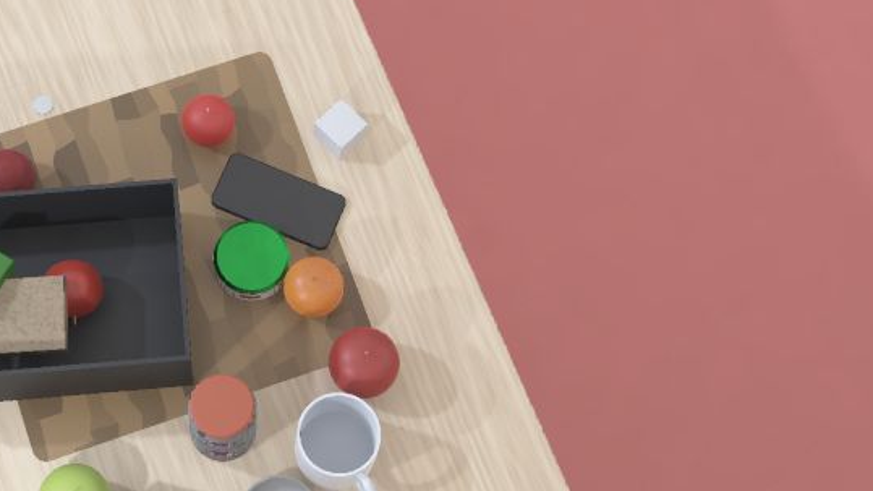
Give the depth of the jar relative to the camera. about 6.9 ft
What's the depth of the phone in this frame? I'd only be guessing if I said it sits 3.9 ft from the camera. about 7.6 ft
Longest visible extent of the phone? about 0.5 ft
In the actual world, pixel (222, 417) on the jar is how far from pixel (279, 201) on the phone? about 1 ft
